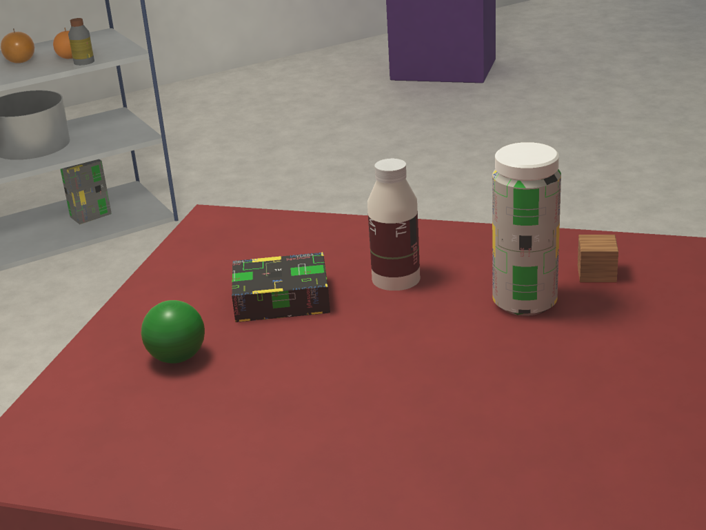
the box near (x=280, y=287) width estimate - 4 inches
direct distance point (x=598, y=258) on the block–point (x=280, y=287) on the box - 12 inches
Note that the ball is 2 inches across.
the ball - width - 2 inches
